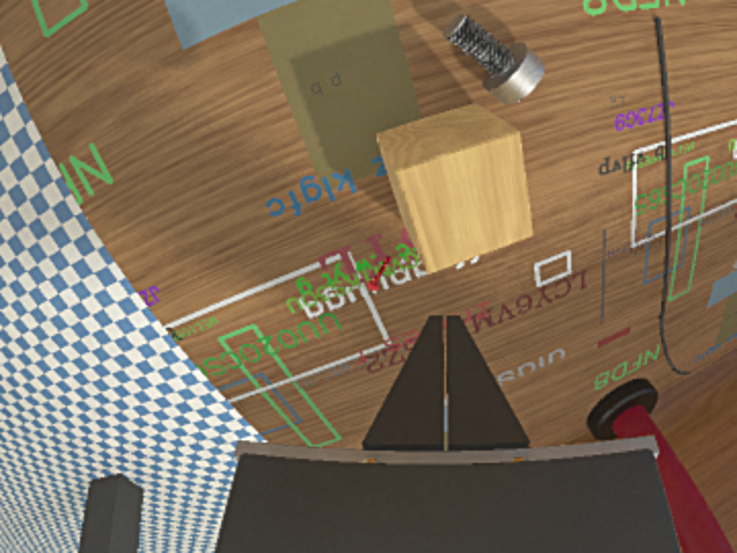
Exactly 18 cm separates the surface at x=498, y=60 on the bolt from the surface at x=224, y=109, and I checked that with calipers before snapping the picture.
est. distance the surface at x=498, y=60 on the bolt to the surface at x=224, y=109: 18 cm.
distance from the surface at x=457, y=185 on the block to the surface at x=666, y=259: 32 cm.
